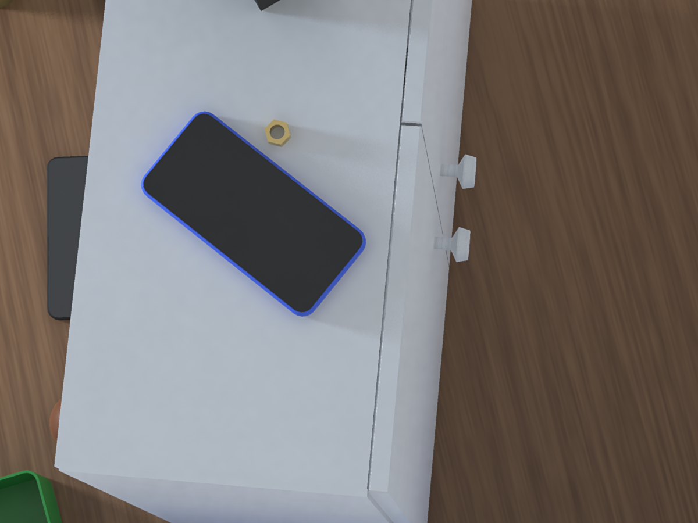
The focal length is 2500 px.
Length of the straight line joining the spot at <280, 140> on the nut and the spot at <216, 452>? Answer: 22 cm
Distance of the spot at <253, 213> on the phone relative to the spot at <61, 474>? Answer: 66 cm
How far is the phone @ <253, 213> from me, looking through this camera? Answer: 171 cm
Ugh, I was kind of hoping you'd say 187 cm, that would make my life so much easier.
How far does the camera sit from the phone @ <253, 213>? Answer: 171 cm
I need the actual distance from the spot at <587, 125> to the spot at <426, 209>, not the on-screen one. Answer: 49 cm
